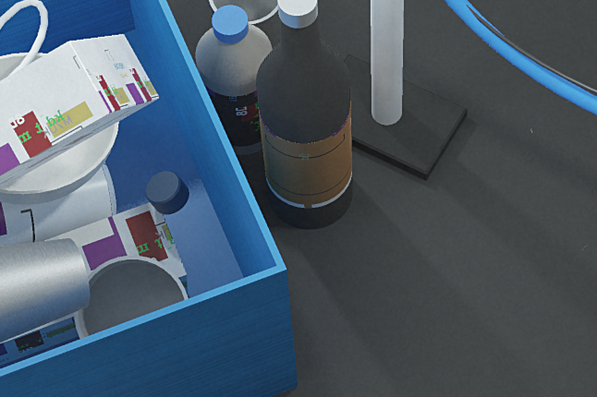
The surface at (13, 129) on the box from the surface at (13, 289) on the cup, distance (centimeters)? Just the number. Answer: 14
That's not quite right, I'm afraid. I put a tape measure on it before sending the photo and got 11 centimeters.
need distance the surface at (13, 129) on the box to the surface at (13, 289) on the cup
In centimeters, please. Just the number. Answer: 11
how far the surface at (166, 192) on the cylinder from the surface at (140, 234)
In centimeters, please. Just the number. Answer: 3
